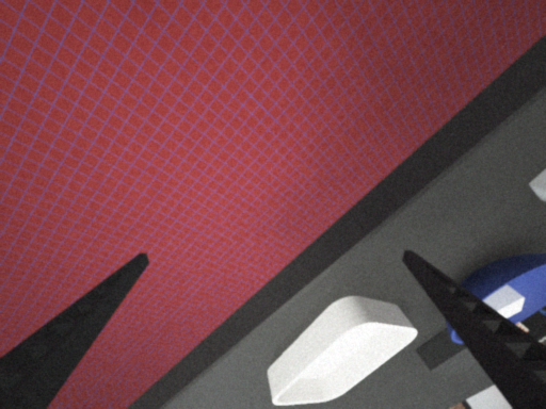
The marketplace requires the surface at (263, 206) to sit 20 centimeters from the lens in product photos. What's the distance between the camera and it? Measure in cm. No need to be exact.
105 centimeters
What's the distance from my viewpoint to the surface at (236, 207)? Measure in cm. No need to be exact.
102 centimeters
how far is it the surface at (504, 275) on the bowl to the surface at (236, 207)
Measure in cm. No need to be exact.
92 centimeters
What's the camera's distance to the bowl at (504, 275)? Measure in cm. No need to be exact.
16 centimeters
